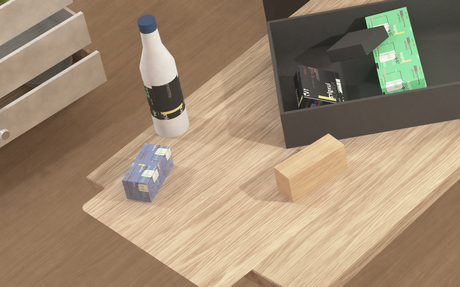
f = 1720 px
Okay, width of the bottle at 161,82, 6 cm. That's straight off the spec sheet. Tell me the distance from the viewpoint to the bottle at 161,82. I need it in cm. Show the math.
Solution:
Physical size ≈ 6.0 cm (given)
Edge pixels: (142, 80), (177, 71)
Size in pixels = sqrt((177 - 142)^2 + (80 - 71)^2) = 36 px
Depth = focal length * physical size / size in pixels = 1720 * 6.0 / 36 = 286.7 cm
